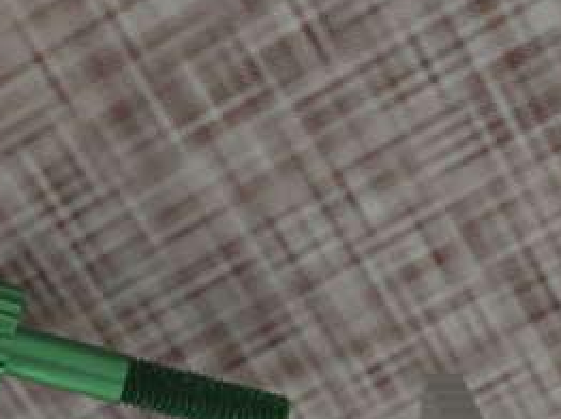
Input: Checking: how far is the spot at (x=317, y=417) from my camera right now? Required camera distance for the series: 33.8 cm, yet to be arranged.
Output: 18 cm
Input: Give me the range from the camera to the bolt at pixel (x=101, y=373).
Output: 15.8 cm
